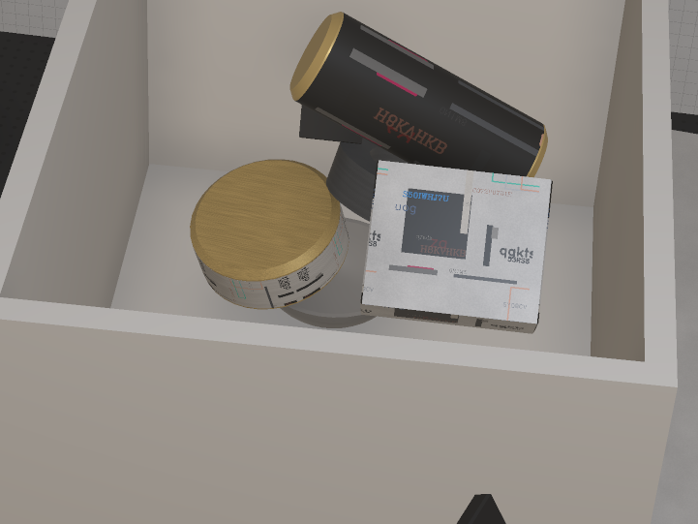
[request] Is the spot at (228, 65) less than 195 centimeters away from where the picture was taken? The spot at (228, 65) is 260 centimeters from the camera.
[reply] No
